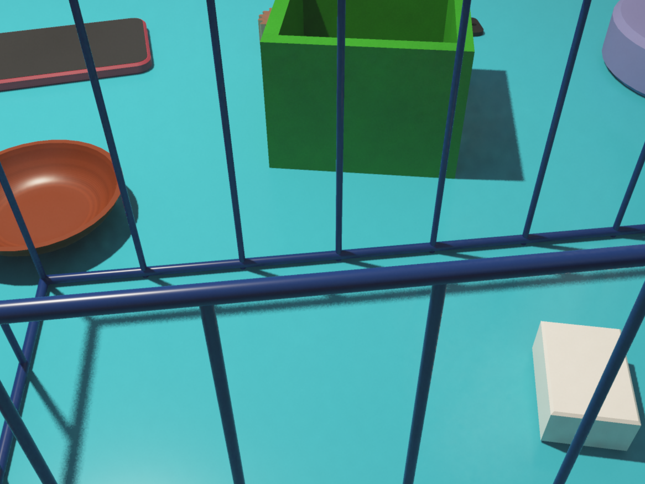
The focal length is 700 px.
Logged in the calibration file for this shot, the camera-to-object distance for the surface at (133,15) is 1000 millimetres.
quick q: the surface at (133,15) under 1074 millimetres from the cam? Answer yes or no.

Yes.

